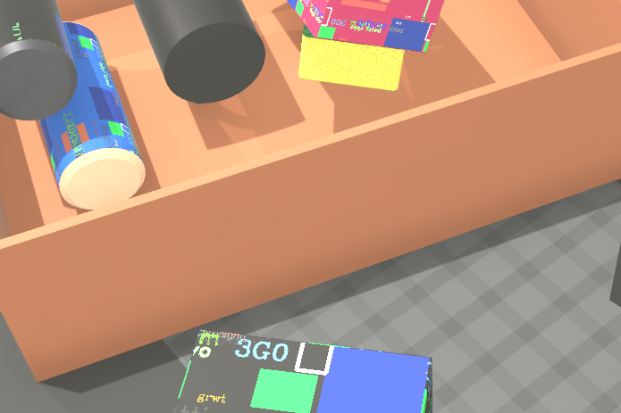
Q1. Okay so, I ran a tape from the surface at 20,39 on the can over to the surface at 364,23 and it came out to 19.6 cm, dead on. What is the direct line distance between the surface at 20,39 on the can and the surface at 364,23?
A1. 19.6 cm

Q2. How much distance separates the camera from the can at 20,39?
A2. 67 cm

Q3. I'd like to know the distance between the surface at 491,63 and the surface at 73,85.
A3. 29.2 cm

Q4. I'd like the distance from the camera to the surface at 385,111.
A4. 78.8 cm

